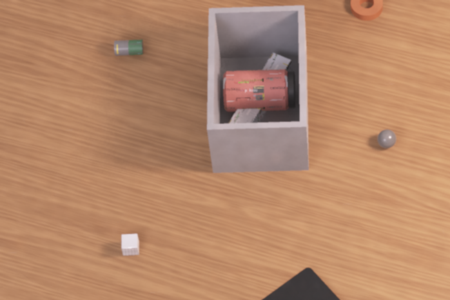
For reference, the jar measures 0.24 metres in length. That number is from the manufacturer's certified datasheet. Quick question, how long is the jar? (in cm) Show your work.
True size ≈ 24.0 cm, as given
There's nothing to calculate: the length is 24.0 cm.
